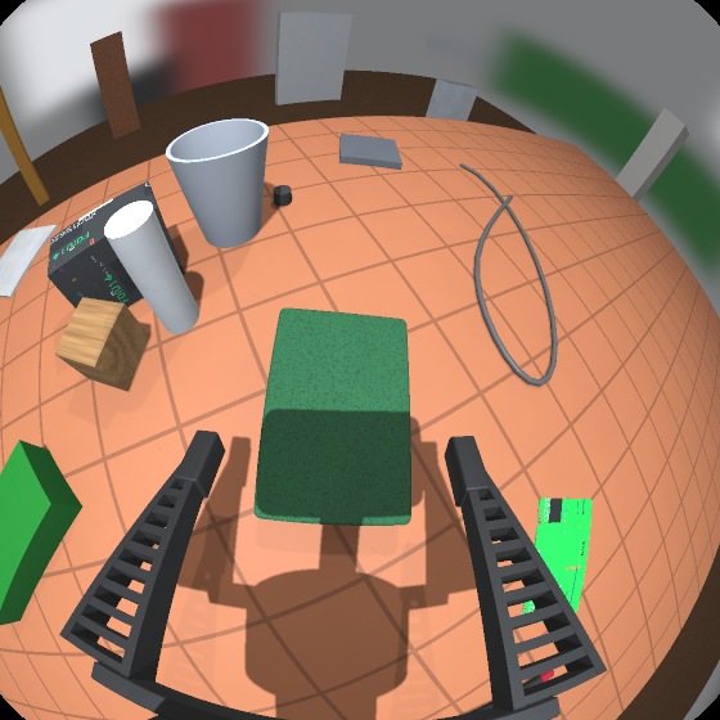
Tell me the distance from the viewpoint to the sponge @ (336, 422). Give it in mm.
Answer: approximately 137 mm
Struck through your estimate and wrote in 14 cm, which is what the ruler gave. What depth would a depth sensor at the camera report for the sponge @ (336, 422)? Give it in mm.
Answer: 140 mm
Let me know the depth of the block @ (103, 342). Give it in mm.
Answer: approximately 123 mm
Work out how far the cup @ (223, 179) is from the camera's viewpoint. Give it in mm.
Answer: approximately 148 mm
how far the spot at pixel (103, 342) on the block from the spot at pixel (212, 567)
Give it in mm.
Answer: approximately 132 mm
